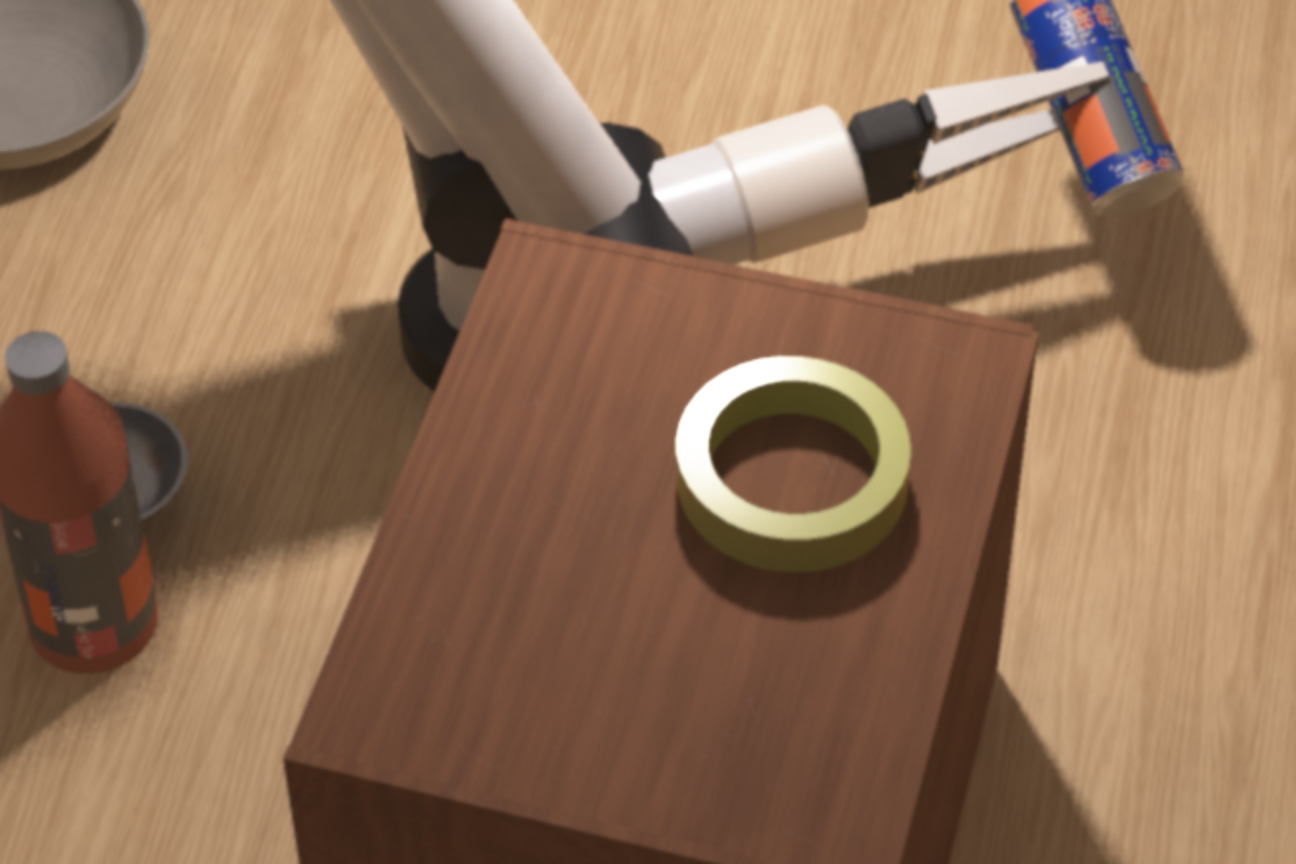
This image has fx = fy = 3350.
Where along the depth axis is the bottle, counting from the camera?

About 1.66 meters.

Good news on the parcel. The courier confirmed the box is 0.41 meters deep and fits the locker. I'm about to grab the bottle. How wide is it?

About 0.07 meters.

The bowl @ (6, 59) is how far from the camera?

About 2.07 meters.

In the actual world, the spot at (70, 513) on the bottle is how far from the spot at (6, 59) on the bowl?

About 0.49 meters.

